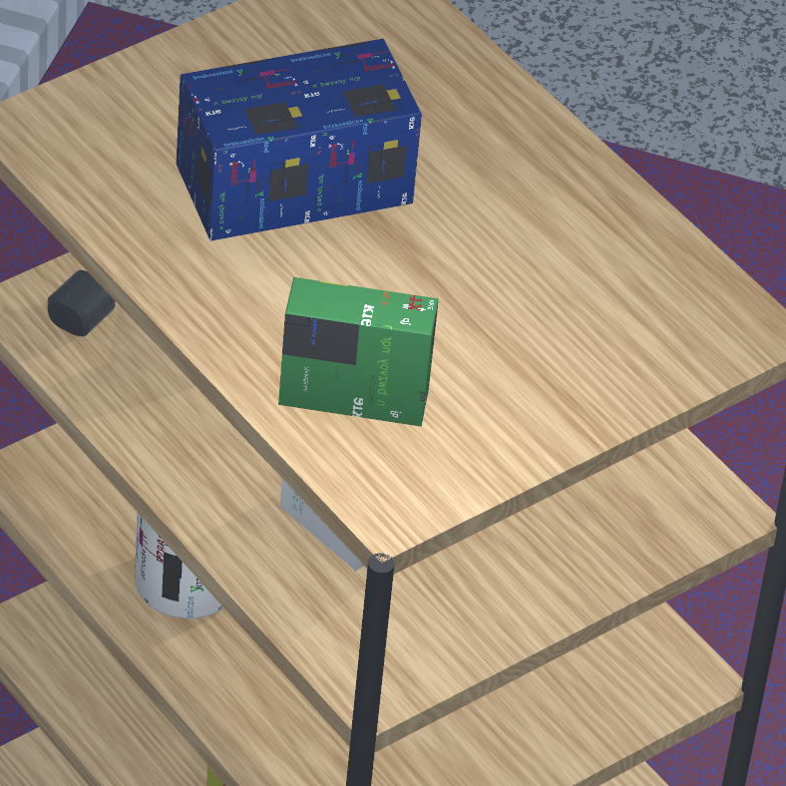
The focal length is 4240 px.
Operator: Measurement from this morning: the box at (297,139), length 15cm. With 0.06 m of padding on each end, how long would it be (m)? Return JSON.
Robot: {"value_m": 0.27}
